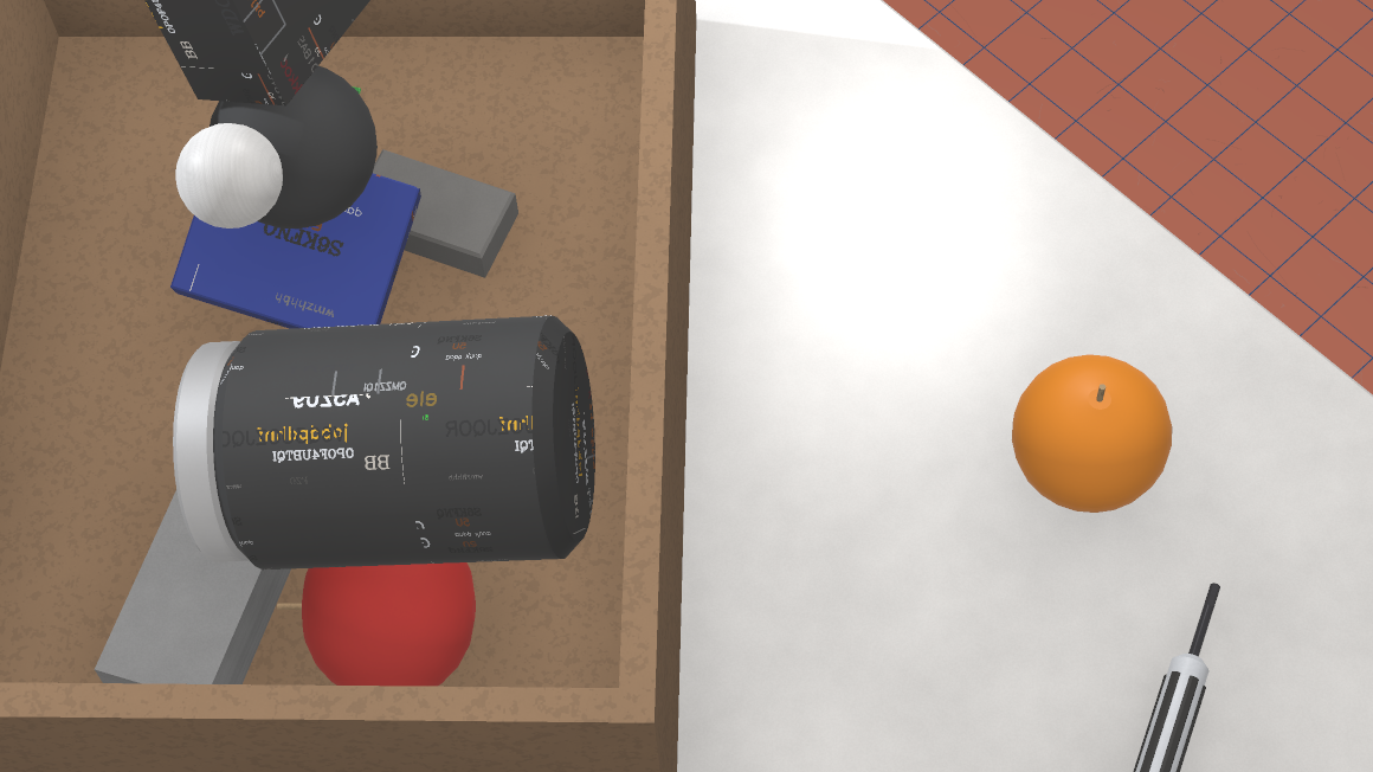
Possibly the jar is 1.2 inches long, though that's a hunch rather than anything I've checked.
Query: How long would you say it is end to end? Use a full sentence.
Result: The true length of the jar, not its pixel size, is 6 inches.
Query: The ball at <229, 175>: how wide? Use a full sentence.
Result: Measured across, the ball at <229, 175> comes to 1.5 inches.
